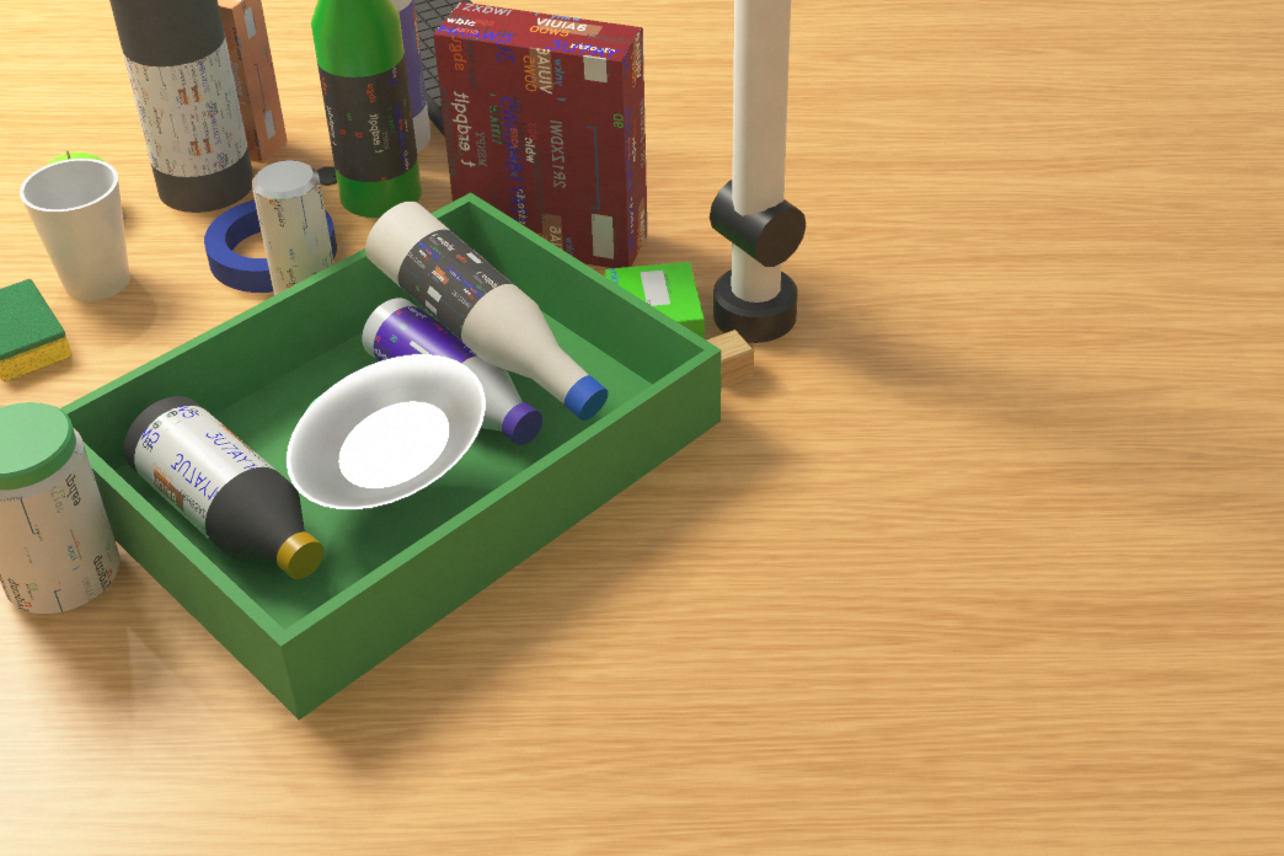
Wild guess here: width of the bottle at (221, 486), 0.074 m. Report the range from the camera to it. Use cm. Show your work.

Real span: about 6.4 cm
Opposite edges: (196, 526), (258, 457)
Span in the image = sqrt((258 - 196)^2 + (526 - 457)^2) = 93 px
Focal length: about 1630 px
Depth = focal length * real span / span in the image = 1630 * 6.4 / 93 = 112.2 cm
